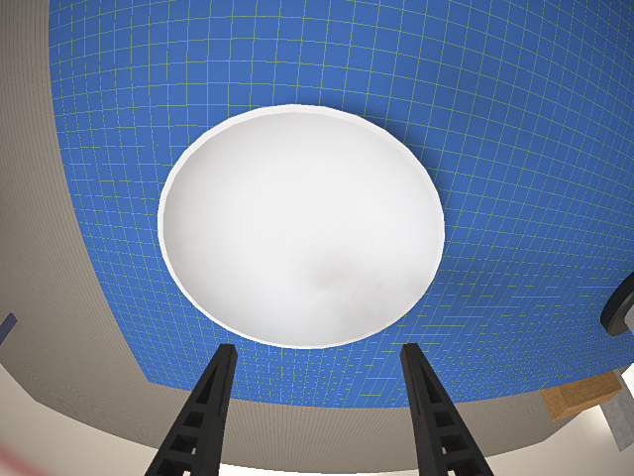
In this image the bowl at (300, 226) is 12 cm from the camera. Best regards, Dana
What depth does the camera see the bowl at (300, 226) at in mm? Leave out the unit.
120
